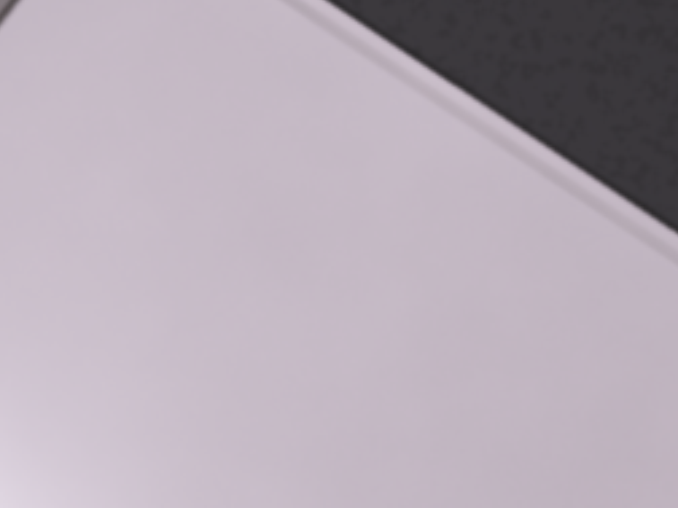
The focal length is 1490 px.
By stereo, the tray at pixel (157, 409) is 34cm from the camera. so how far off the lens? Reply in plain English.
The camera is 34cm from the tray at pixel (157, 409).

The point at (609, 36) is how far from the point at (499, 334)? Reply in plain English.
Straight line: 7.8cm.

